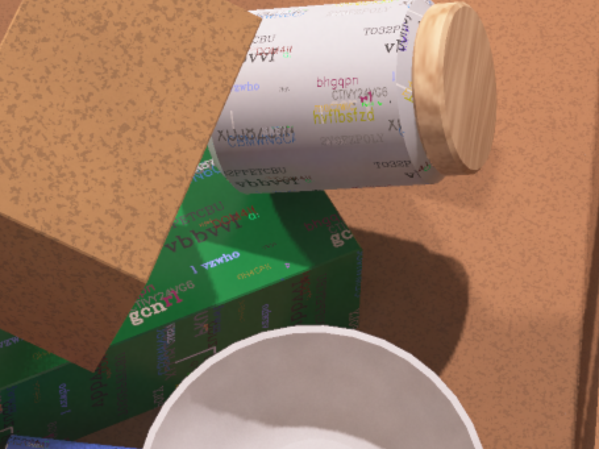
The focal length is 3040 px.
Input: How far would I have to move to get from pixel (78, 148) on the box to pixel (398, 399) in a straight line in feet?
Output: 0.6 ft
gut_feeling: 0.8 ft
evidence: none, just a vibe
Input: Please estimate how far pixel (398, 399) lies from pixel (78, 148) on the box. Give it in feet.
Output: 0.6 ft
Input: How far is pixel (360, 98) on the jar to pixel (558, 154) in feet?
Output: 0.7 ft
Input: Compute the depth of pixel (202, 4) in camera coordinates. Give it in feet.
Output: 4.2 ft
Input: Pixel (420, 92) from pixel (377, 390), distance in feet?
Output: 0.4 ft
